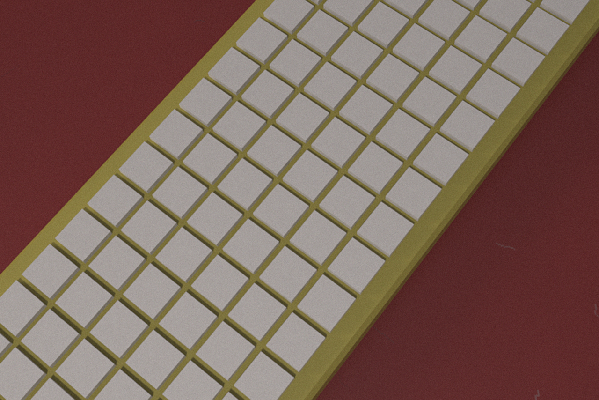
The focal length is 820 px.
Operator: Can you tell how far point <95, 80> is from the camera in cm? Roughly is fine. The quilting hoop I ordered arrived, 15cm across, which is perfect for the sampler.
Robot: That's 38cm.
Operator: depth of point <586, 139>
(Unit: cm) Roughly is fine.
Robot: About 35cm from the camera.
